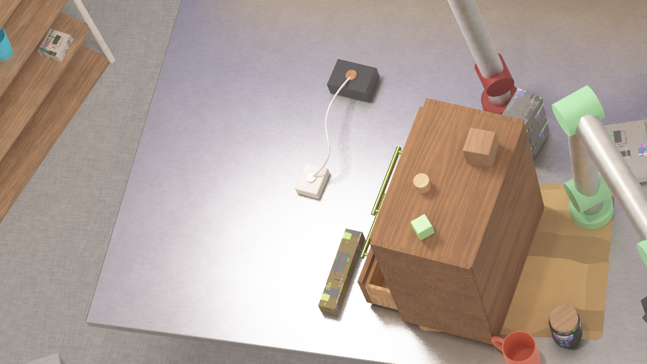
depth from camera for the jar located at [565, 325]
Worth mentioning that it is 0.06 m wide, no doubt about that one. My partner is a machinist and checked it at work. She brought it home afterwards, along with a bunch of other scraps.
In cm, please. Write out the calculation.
True span = 6.0 cm (from the question)
Opposite edges: (550, 329), (579, 321)
Span in the image = sqrt((579 - 550)^2 + (329 - 321)^2) = 30 px
Focal length ≈ 1920 px
Distance from the camera = focal length * true span / span in the image = 1920 * 6.0 / 30 = 384.0 cm
